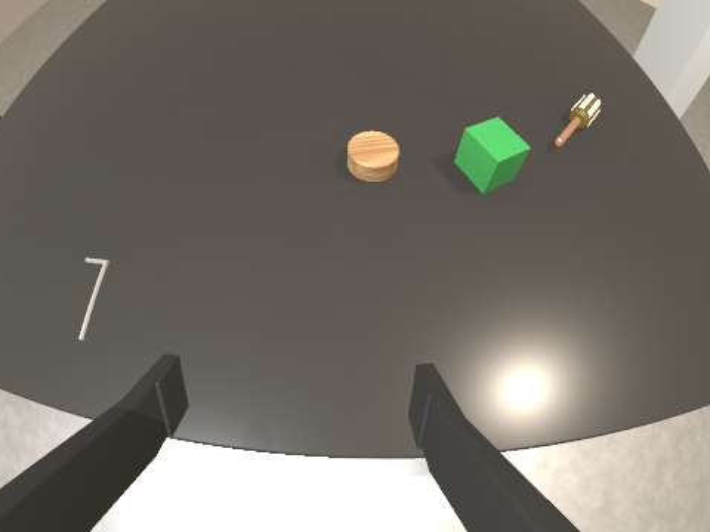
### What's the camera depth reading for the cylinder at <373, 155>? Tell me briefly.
The depth is 291 millimeters.

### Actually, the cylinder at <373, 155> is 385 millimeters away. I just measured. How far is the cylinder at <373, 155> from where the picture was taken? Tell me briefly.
That's 385 millimeters.

